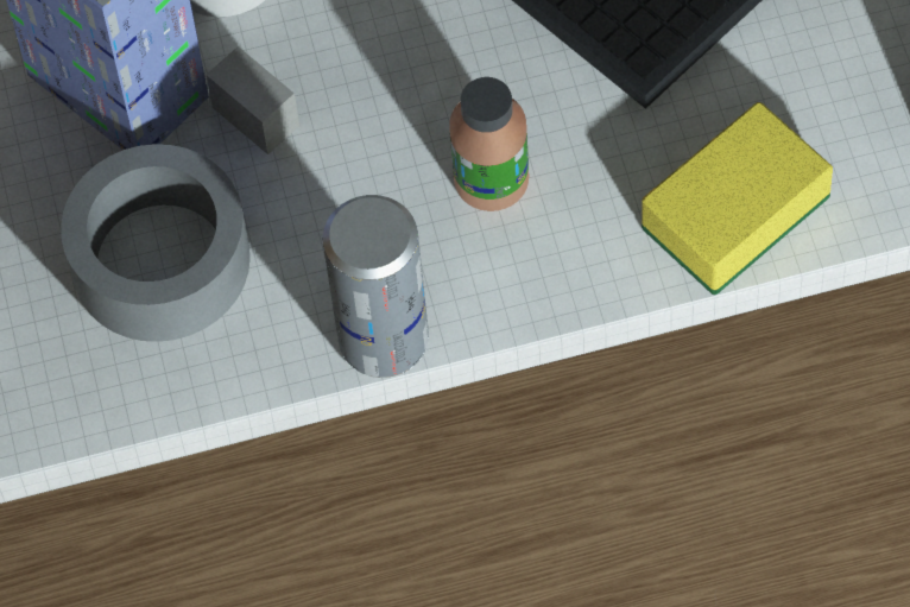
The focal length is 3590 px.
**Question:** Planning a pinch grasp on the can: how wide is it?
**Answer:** Looks like 0.05 metres.

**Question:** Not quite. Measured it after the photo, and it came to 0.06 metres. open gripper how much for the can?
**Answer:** I'll go with the given 0.06 metres.

